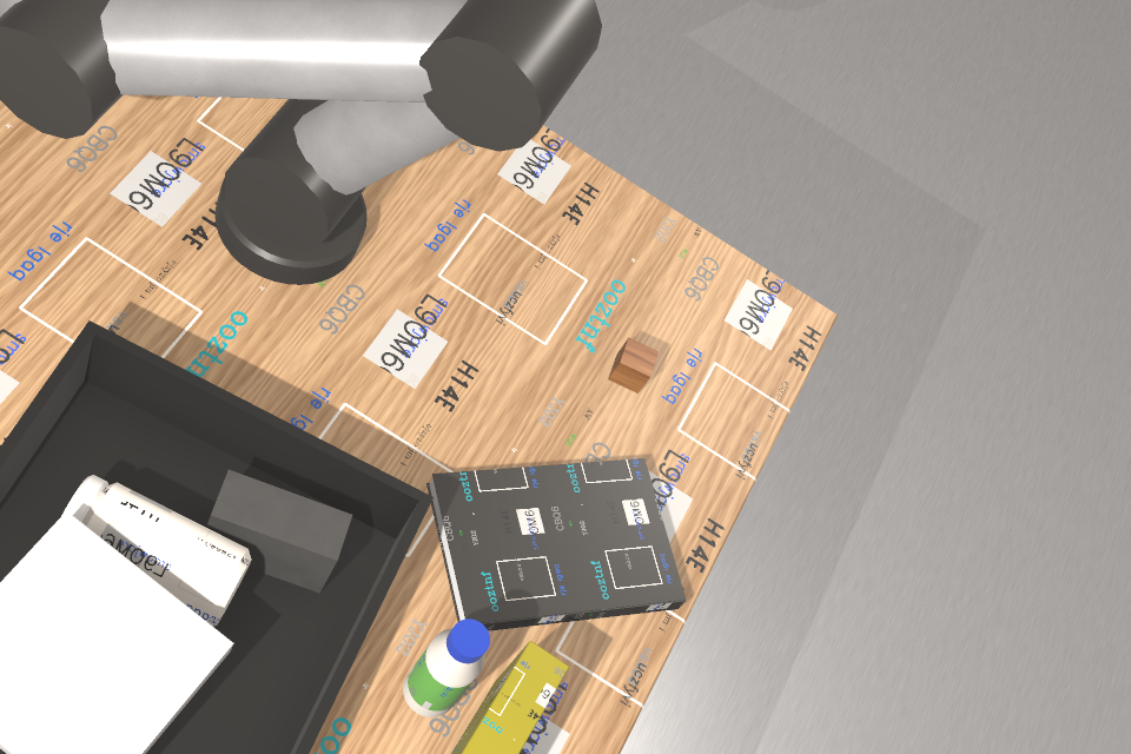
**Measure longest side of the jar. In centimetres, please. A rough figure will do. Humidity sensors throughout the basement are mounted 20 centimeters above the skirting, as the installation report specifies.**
14

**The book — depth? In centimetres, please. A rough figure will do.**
139

